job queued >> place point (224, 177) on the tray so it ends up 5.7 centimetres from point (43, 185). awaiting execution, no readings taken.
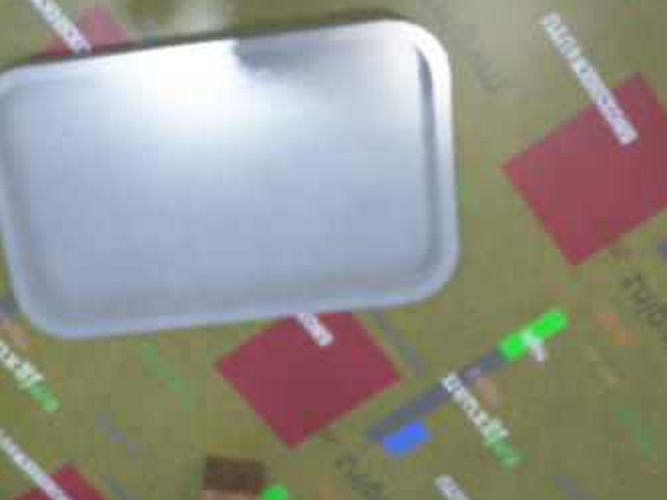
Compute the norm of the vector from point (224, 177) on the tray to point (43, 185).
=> I'd say 7.6 centimetres.
